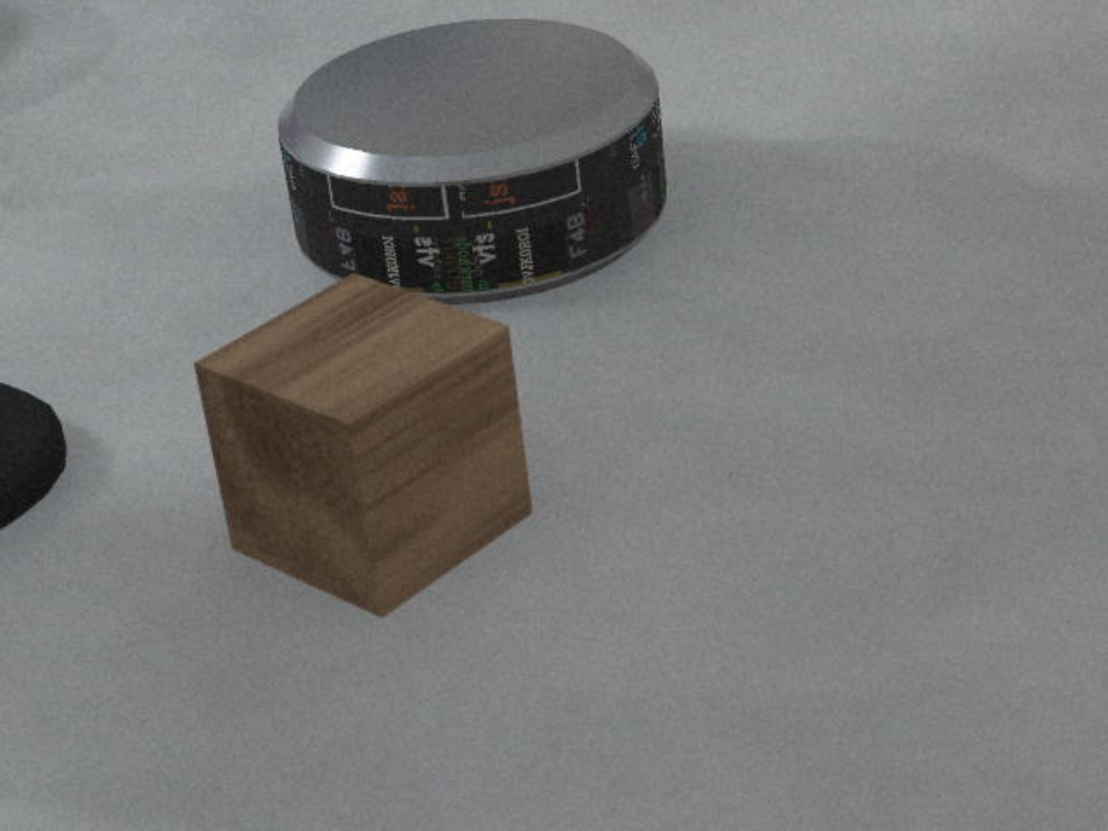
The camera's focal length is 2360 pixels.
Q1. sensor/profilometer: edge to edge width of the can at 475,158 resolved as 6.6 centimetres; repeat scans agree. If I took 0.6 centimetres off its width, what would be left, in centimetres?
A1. 6 centimetres

